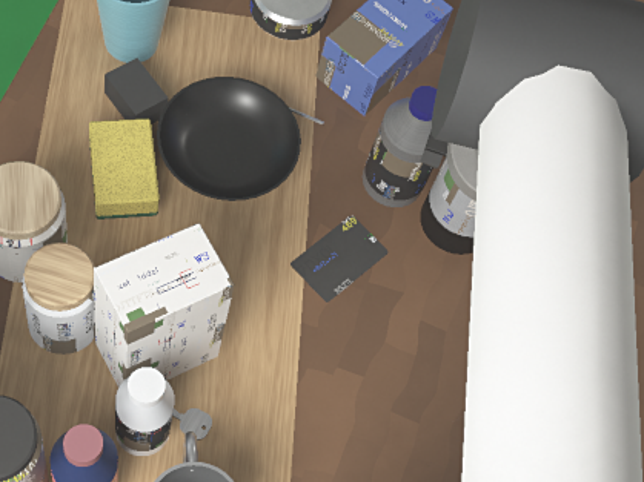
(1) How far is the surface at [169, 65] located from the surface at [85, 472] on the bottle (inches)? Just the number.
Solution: 18.9
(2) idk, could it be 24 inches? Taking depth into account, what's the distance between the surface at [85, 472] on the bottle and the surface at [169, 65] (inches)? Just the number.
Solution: 18.9
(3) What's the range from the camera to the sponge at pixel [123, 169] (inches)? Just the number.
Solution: 45.3
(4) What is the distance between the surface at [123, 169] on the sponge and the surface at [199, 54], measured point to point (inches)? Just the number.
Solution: 7.1
